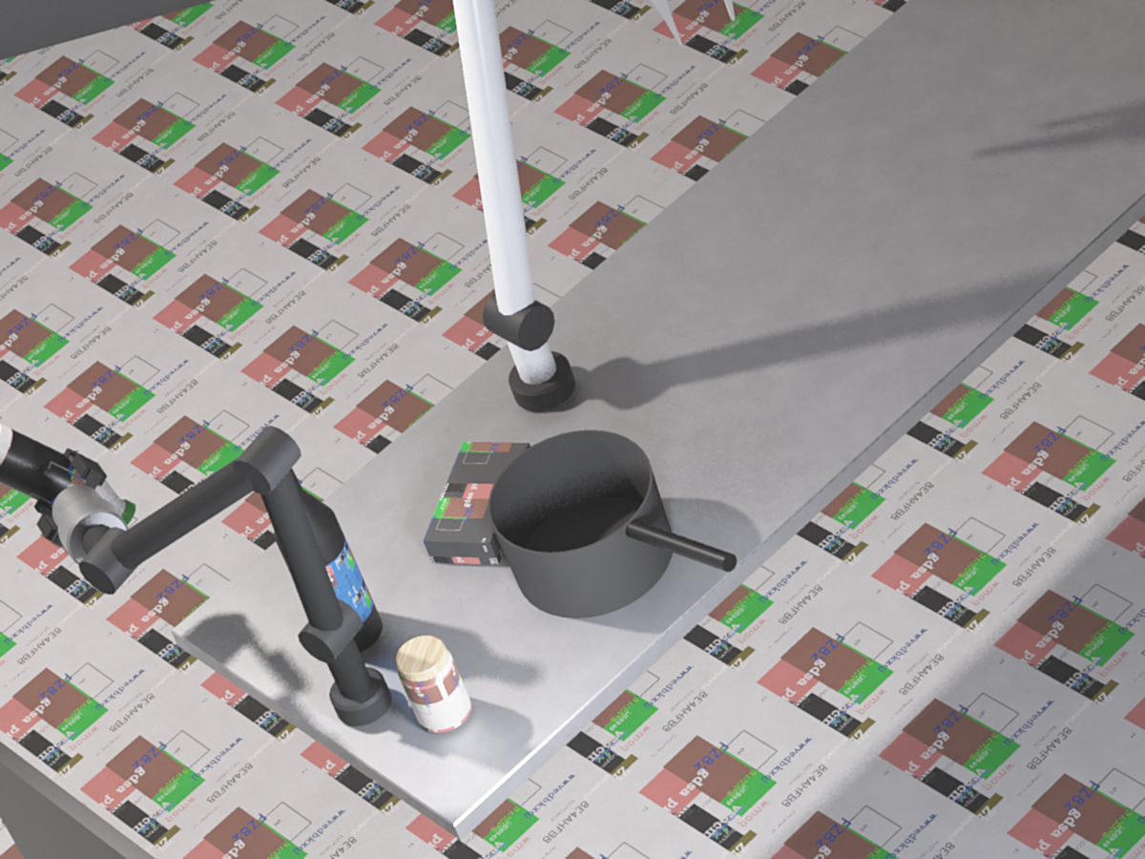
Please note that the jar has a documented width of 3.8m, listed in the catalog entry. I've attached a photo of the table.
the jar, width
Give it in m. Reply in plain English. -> That 3.8m doesn't fit this picture. I'd estimate 0.06m.
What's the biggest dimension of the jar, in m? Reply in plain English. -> Maybe 0.12m.
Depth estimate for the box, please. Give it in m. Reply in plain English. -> Around 4.62m.
